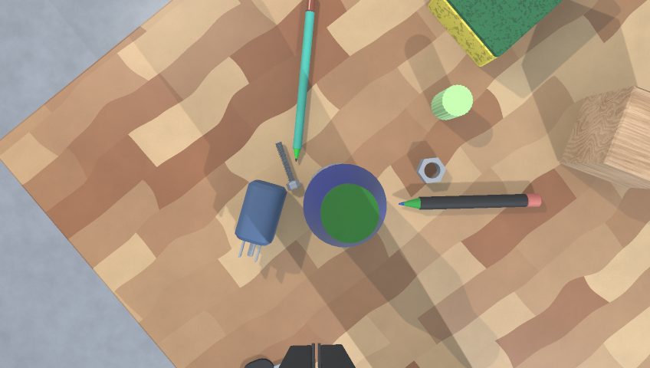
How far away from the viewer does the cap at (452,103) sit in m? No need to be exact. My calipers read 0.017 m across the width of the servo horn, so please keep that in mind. 0.32 m
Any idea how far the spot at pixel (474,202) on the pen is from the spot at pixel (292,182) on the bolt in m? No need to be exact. 0.15 m
